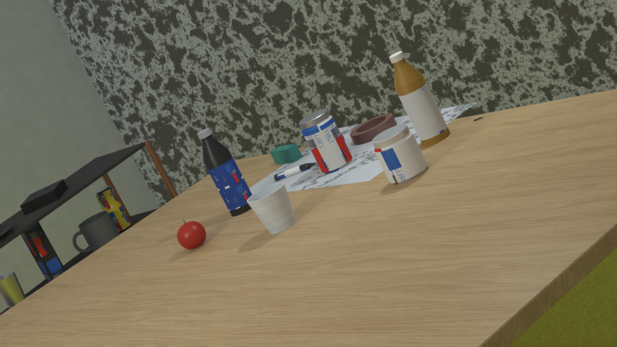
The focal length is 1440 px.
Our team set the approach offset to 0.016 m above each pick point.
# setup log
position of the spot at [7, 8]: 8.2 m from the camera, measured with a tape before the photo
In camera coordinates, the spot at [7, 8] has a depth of 8.2 m.
